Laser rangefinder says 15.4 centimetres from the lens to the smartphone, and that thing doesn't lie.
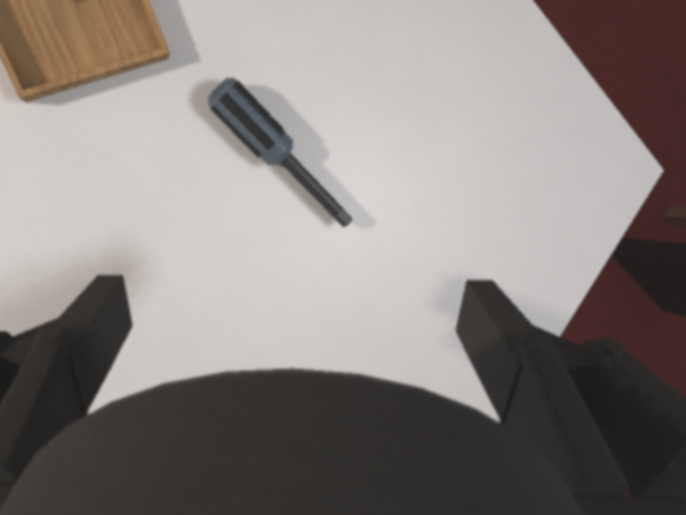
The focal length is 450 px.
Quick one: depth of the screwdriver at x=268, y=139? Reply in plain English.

The z-distance from the camera to the screwdriver at x=268, y=139 is 22.9 centimetres.

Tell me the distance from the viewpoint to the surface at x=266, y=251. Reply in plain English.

The surface at x=266, y=251 has a depth from the camera of 25.9 centimetres.

